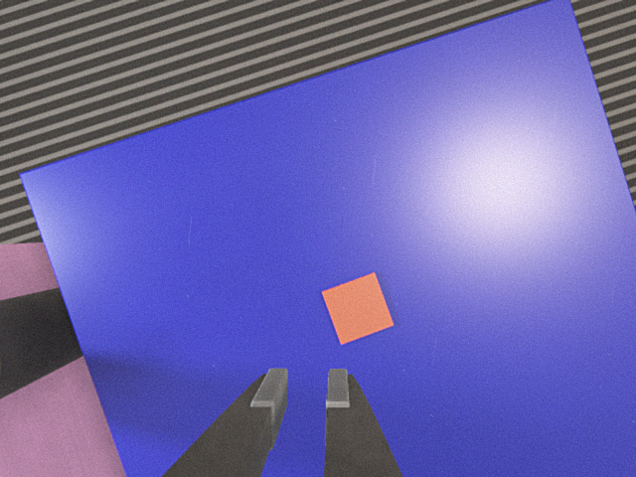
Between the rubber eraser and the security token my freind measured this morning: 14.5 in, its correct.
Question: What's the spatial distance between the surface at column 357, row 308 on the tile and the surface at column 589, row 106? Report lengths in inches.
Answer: approximately 10.8 in

